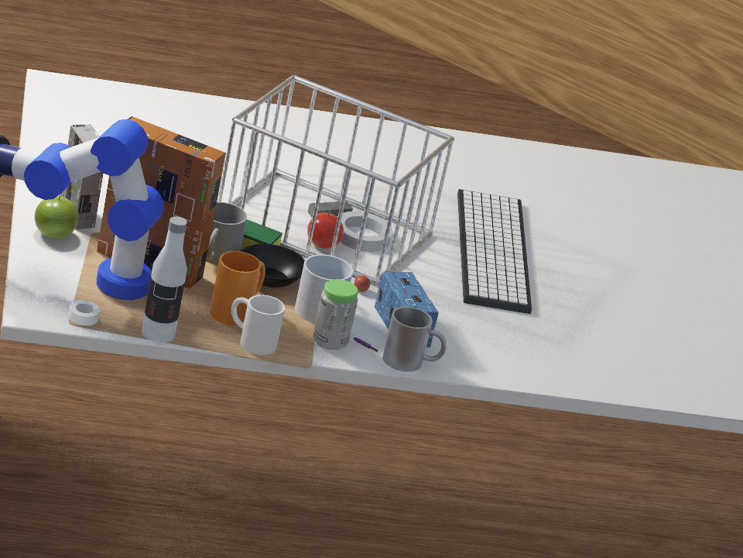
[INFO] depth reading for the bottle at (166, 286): 4.75 m
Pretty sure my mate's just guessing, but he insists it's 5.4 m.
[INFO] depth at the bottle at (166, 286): 4.75 m
